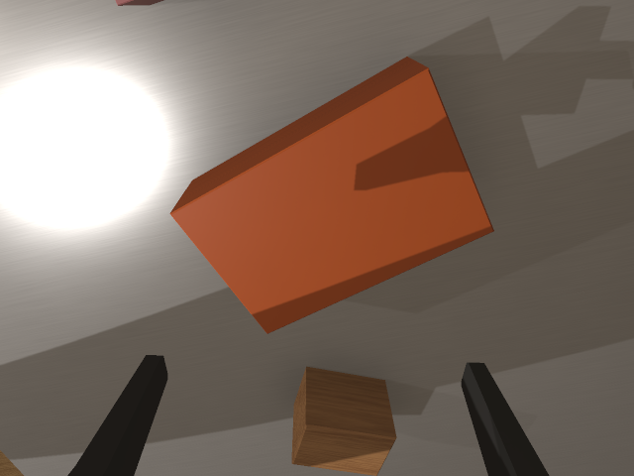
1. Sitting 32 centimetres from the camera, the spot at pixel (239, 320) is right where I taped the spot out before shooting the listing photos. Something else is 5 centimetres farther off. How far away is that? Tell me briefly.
That comes to 37 centimetres.
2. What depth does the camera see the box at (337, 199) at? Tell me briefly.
Measured from the camera, the box at (337, 199) is 21.9 centimetres away.
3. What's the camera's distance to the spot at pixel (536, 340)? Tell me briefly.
The camera sees the spot at pixel (536, 340) at a depth of 33.4 centimetres.
